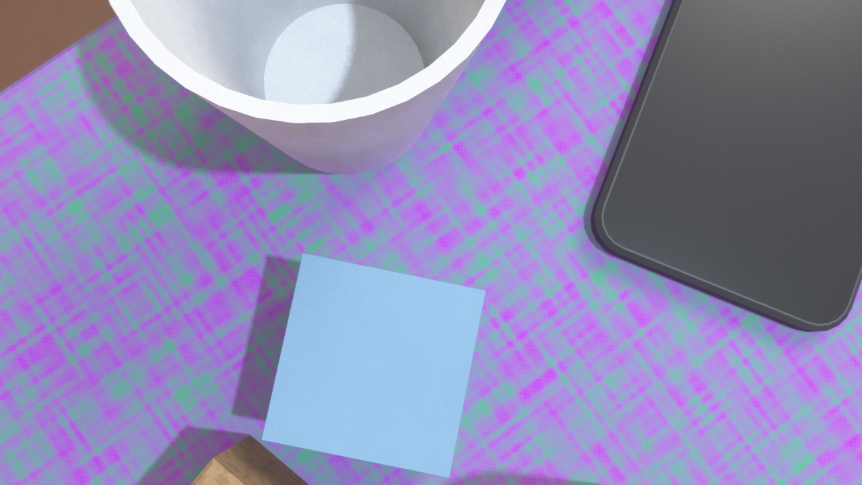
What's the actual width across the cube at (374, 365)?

~41 millimeters.

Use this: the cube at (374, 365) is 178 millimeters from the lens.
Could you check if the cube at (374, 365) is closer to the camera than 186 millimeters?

Yes.

